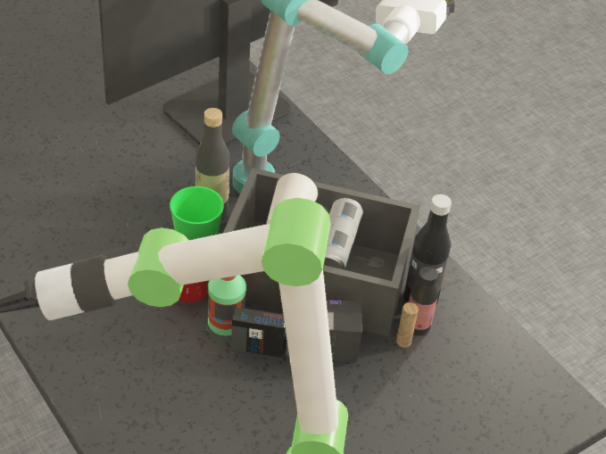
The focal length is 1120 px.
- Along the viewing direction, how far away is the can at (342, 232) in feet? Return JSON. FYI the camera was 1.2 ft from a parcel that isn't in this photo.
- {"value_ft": 6.1}
